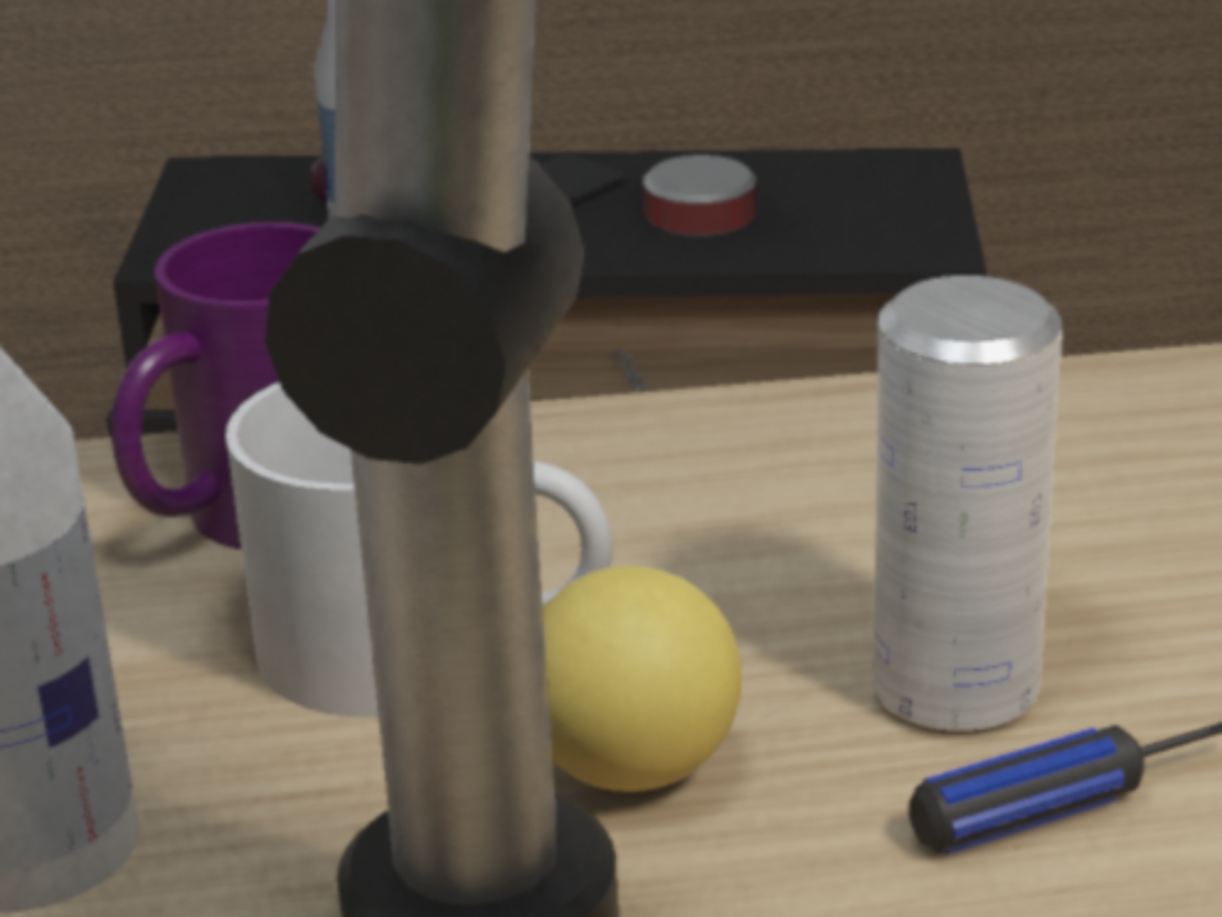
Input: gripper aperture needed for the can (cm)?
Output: Around 5 centimetres, I'd say.
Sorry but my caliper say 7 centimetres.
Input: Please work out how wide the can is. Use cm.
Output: The stated value is 7 centimetres.
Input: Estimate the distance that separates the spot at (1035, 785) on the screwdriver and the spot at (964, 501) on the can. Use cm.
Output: It comes to 11 centimetres.
